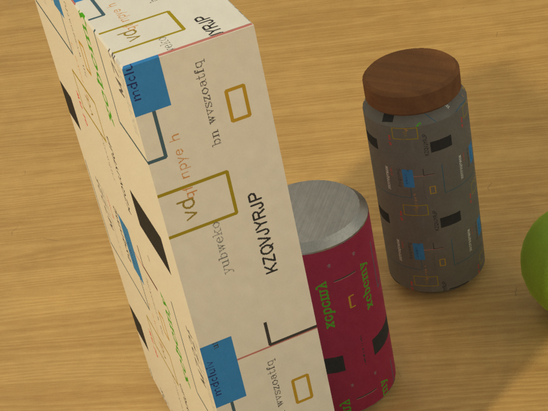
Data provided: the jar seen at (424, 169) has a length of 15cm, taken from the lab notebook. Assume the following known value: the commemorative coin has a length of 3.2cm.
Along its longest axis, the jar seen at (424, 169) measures 15cm.
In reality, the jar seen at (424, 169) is 6cm wide.
